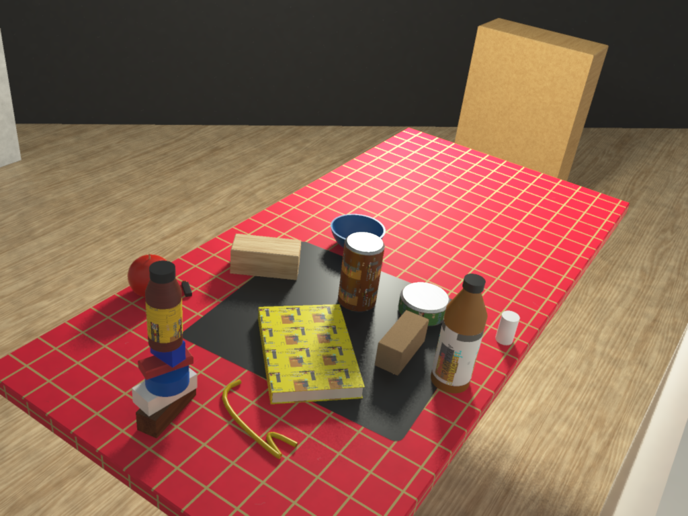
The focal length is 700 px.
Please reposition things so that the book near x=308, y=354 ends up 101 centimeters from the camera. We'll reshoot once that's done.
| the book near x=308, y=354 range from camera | 104.6 centimeters. |
